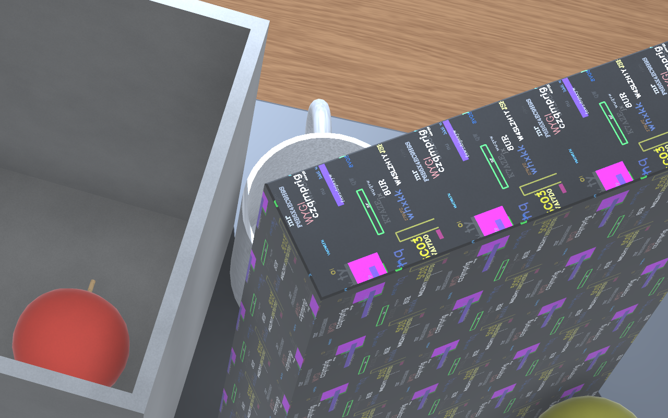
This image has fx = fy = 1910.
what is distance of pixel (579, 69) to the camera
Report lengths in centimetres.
That's 202.8 cm.
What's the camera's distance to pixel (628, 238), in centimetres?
It's roughly 82 cm from the lens.
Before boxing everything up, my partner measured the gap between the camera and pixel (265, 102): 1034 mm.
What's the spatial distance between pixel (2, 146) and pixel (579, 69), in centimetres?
100.1 cm
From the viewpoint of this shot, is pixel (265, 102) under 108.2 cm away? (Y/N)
Y
